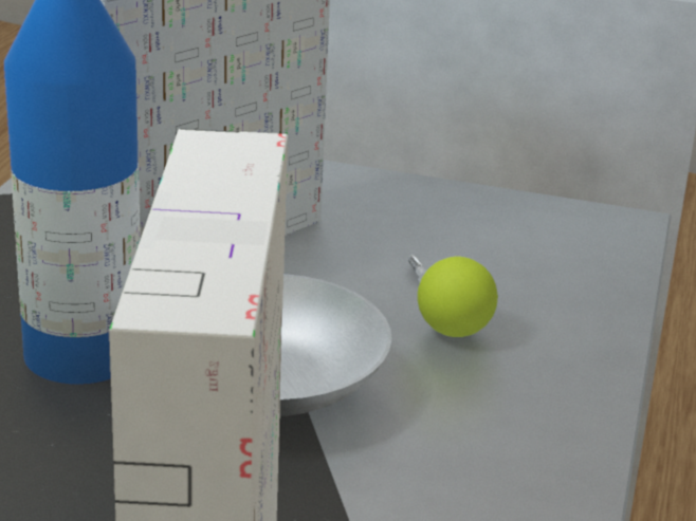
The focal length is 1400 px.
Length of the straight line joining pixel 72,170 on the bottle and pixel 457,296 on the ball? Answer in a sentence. The distance is about 308 mm.
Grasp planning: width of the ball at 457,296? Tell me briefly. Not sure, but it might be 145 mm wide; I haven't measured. Something like 61 mm.
